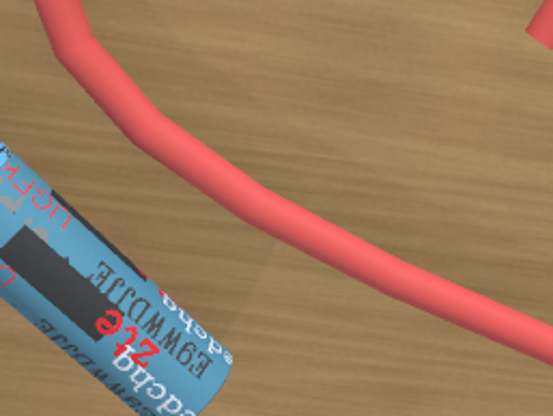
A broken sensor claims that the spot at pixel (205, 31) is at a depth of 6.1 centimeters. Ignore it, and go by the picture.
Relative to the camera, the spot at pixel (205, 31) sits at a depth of 13.3 centimeters.
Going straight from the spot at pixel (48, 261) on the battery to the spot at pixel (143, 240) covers 1.7 centimeters.
